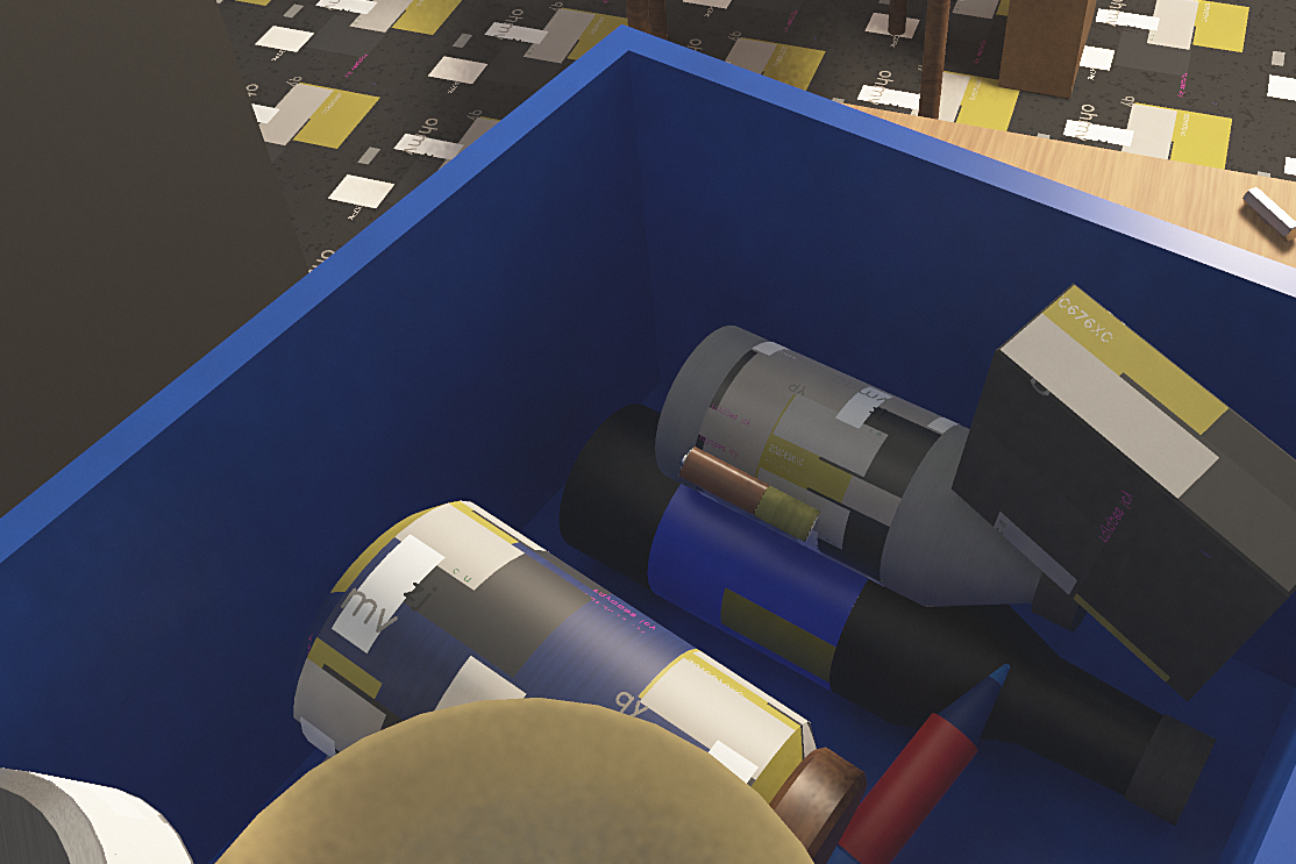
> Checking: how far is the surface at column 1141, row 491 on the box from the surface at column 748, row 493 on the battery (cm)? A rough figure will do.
approx. 13 centimeters
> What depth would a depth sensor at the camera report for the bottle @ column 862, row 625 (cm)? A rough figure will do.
approx. 45 centimeters
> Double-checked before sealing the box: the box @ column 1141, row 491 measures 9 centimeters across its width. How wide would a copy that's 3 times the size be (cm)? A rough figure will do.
27 centimeters
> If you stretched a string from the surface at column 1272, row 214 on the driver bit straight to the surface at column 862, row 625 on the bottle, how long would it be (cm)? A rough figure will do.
approx. 35 centimeters
